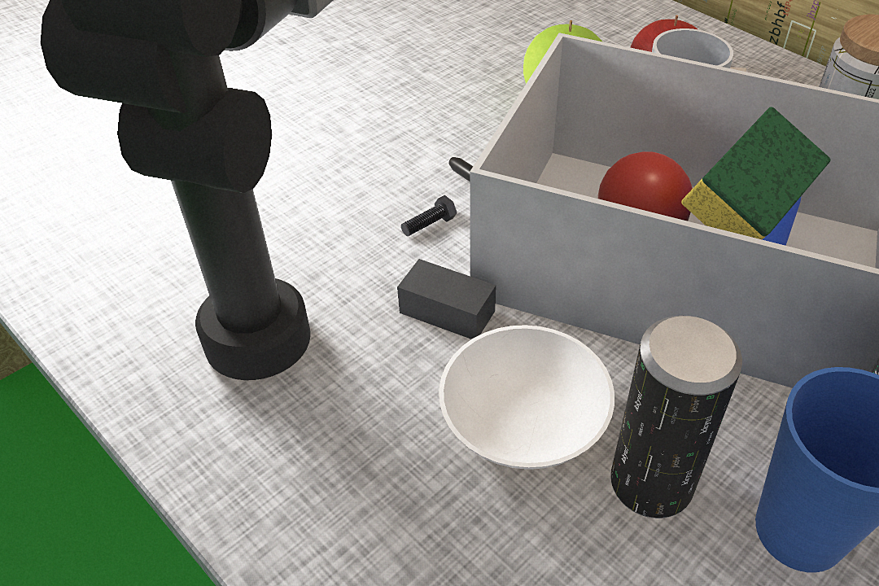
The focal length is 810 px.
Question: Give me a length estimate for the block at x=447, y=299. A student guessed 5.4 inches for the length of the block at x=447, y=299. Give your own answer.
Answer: About 2.8 inches, I think.

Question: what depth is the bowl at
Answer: I'd estimate 21.9 inches.

